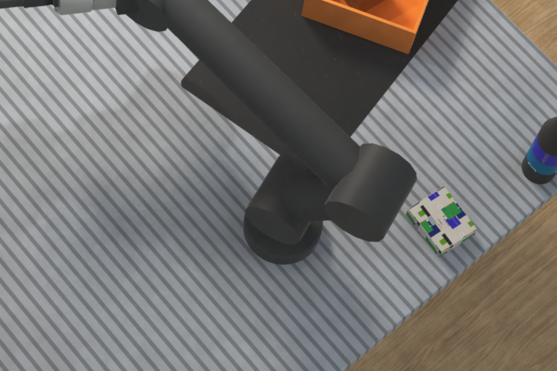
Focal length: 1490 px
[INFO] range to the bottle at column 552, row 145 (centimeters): 239
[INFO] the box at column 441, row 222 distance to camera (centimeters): 245
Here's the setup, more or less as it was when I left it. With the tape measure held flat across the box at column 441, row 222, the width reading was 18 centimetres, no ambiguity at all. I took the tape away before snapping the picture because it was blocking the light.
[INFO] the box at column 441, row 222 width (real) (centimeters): 18
